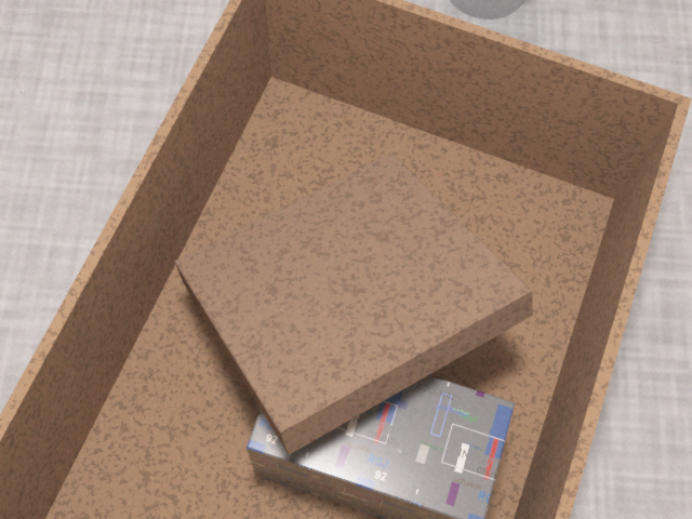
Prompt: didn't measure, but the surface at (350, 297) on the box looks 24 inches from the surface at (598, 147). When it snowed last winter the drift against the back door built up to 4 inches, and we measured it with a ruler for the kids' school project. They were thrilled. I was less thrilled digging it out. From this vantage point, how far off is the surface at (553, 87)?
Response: The surface at (553, 87) is at a depth of 21 inches.

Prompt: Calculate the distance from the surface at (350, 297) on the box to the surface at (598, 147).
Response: The straight-line distance between the surface at (350, 297) on the box and the surface at (598, 147) is 8 inches.

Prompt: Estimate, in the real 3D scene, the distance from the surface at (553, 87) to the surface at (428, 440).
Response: The direct distance between the surface at (553, 87) and the surface at (428, 440) works out to 9 inches.

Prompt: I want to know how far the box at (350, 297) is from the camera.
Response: In camera coordinates, the box at (350, 297) has a depth of 18 inches.

